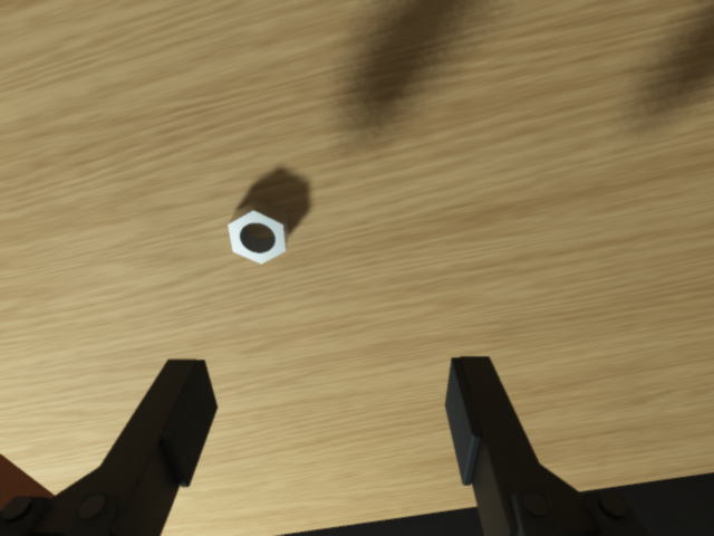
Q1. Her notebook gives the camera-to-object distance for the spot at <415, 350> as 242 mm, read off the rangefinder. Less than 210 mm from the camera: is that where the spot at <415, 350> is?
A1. No

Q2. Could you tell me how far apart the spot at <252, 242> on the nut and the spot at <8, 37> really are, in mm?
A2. Straight line: 112 mm.

